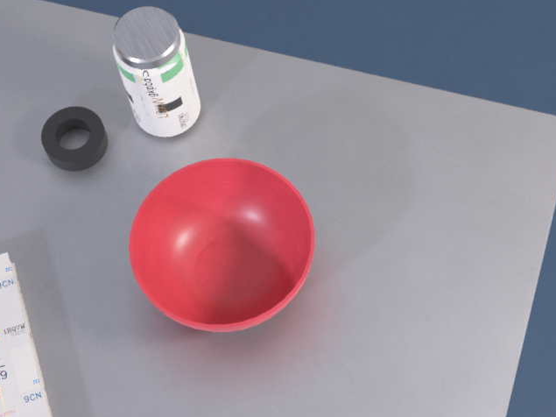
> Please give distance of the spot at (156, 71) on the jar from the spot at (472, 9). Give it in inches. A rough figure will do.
~51in
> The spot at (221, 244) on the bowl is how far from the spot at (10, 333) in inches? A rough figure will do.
~8in
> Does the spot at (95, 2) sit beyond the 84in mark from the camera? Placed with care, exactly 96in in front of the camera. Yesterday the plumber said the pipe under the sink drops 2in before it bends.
yes
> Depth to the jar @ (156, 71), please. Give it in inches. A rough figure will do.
~47in
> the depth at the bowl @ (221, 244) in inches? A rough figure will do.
~49in
